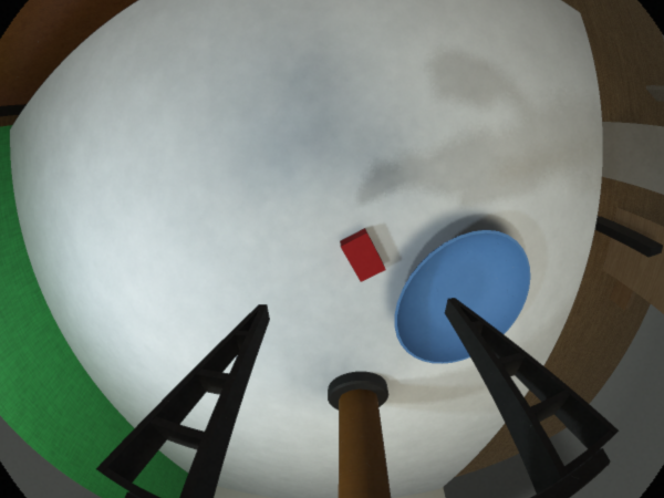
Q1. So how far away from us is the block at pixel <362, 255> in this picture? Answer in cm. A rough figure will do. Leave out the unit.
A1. 23

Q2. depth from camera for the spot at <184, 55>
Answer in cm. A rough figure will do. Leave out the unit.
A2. 17

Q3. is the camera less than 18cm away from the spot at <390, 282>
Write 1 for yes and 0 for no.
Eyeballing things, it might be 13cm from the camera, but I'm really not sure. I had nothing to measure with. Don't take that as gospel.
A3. 0

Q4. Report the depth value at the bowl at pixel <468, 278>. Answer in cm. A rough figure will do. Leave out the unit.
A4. 25

